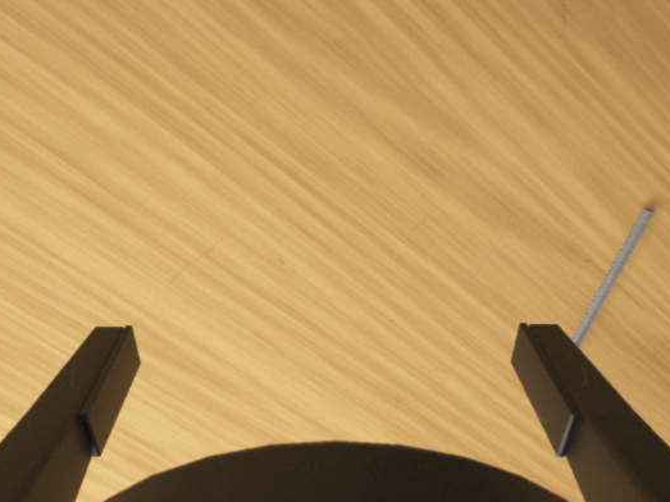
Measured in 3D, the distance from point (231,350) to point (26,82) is 12.3 cm.
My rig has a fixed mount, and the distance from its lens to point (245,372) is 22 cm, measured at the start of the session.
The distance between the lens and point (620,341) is 21.7 cm.
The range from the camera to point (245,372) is 22 cm.
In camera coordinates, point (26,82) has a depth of 16.5 cm.
